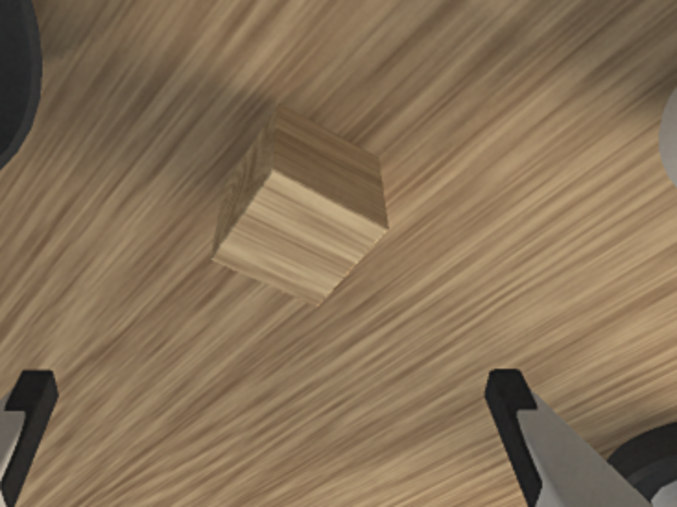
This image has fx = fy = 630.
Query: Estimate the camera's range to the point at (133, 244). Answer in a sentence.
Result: Along the camera's viewing axis, the point at (133, 244) is 0.262 m out.
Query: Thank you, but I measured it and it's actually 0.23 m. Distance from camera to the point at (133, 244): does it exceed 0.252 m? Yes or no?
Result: no
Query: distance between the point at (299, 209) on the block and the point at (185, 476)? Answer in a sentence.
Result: Measured in 3D, the distance from the point at (299, 209) on the block to the point at (185, 476) is 0.224 m.
